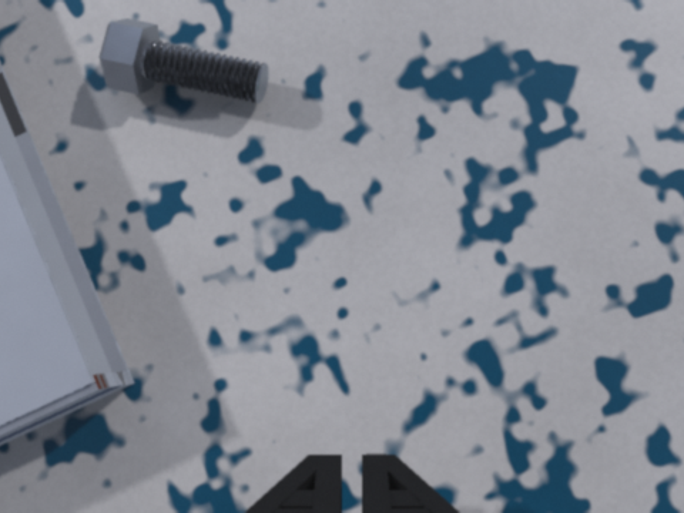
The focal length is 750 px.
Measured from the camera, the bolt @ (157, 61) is 106 mm away.
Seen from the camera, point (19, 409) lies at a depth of 94 mm.
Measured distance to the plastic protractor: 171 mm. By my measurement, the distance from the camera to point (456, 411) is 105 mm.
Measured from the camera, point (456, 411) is 105 mm away.
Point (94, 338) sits 106 mm from the camera.
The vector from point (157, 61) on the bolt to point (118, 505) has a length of 63 mm.
